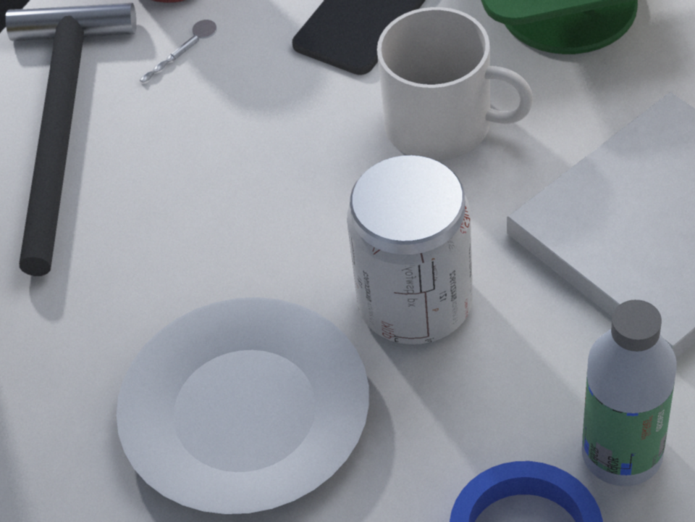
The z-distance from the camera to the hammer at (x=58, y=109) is 52.3 inches.
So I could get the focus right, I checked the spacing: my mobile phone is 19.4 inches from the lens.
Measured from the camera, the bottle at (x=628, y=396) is 40.1 inches away.
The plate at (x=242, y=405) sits 45.8 inches from the camera.
